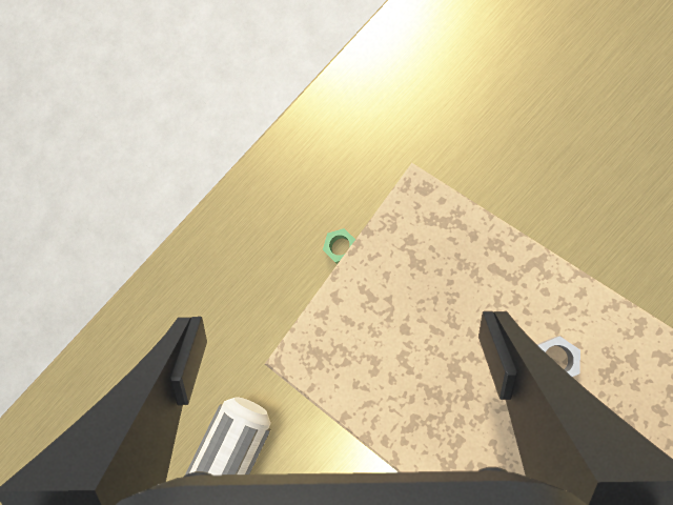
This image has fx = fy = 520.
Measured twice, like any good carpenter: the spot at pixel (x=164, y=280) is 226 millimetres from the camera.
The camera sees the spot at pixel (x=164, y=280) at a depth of 226 millimetres.
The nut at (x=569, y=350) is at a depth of 121 millimetres.
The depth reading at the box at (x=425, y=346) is 131 millimetres.
